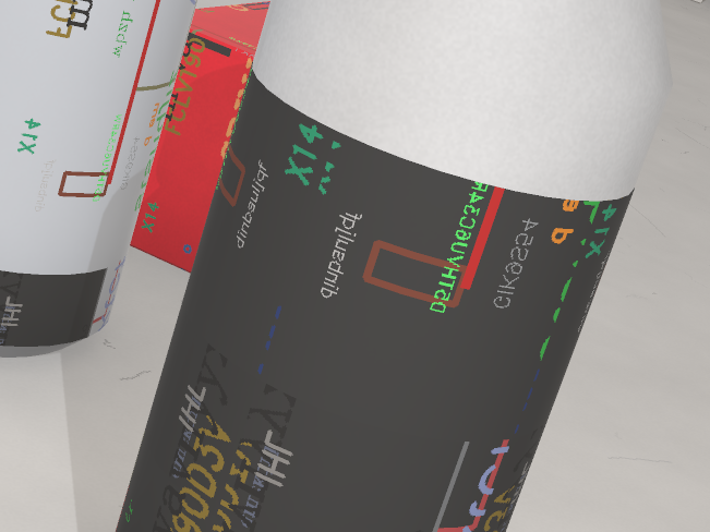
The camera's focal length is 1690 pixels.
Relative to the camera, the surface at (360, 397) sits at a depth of 259 millimetres.
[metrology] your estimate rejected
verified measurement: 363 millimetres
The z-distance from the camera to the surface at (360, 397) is 363 millimetres.
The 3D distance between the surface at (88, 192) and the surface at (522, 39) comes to 236 millimetres.
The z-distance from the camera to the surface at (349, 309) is 358 millimetres.
